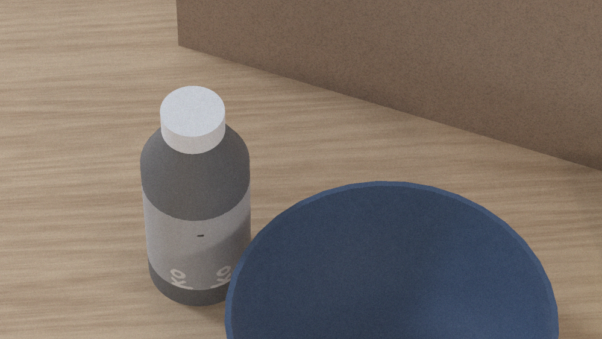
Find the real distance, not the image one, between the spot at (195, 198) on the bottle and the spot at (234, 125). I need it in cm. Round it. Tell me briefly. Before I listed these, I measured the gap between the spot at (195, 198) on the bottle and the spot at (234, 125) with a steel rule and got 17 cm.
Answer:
17 cm
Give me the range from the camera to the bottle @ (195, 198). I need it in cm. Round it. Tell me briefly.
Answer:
Depth: 109 cm.
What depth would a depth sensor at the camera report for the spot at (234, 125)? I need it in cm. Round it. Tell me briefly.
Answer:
The depth is 125 cm.
